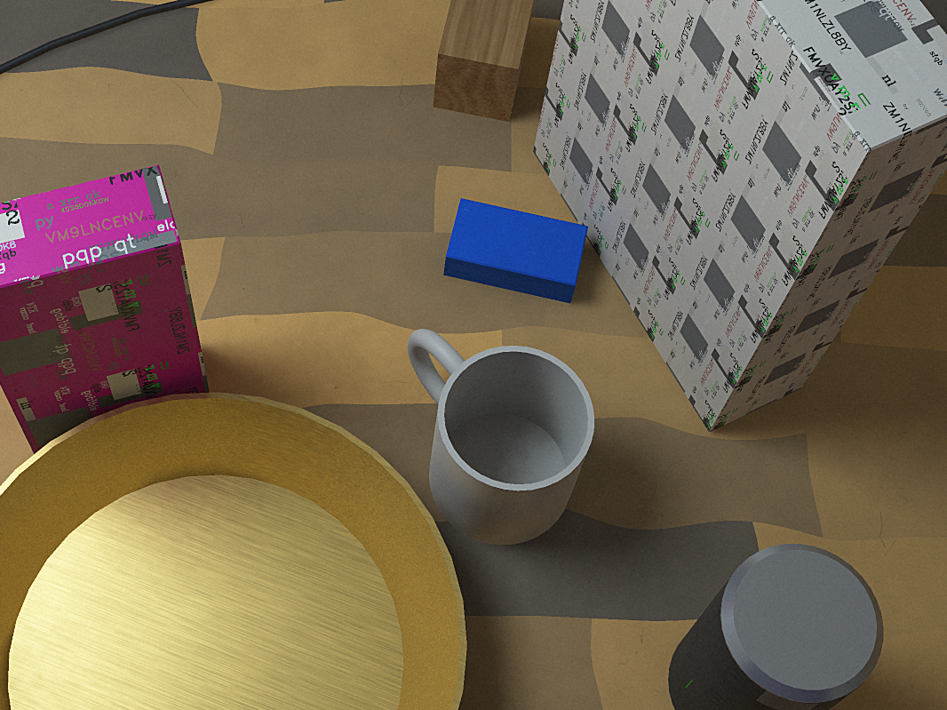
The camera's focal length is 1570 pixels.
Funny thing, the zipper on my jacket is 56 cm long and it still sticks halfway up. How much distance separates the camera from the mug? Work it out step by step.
Actual size: about 7.5 cm
Edges: (432, 442), (594, 415)
Size in the image = sqrt((594 - 432)^2 + (442 - 415)^2) = 164 px
Depth = focal length * actual size / size in the image = 1570 * 7.5 / 164 = 71.8 cm
